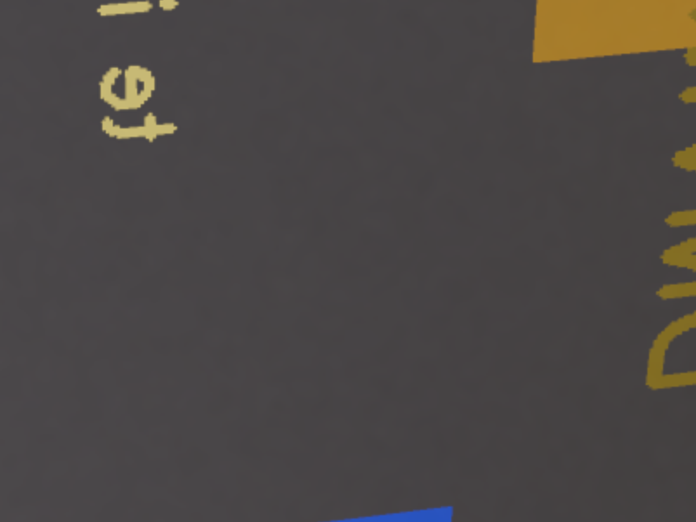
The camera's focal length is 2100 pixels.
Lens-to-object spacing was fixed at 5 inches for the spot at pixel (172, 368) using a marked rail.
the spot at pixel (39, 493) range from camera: 5.1 inches
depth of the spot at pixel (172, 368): 5 inches
